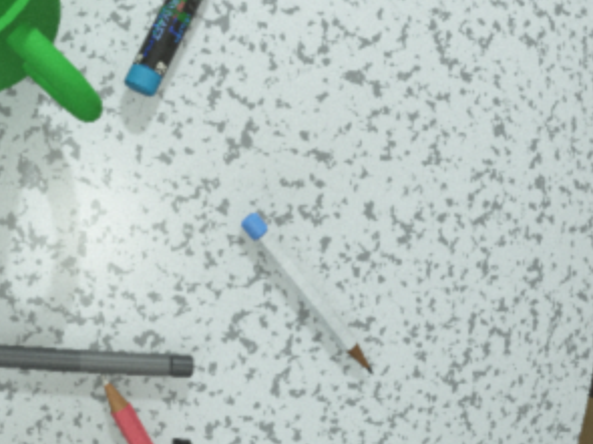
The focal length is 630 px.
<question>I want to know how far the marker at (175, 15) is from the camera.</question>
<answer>23.8cm</answer>
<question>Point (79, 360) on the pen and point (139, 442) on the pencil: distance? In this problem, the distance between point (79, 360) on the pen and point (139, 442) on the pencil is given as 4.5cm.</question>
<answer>4.5cm</answer>
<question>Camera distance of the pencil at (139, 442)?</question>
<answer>24.8cm</answer>
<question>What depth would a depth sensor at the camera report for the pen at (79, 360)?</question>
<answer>23.8cm</answer>
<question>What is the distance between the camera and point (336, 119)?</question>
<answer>27.7cm</answer>
